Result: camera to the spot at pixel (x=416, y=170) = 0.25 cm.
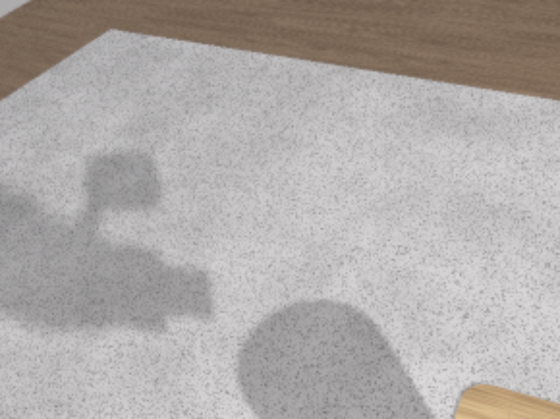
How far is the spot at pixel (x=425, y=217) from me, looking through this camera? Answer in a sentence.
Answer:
The camera is 35.9 cm from the spot at pixel (x=425, y=217).
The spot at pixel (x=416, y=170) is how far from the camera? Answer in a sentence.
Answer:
About 39.8 cm, going by the photo. Is 0.25 cm a typo?
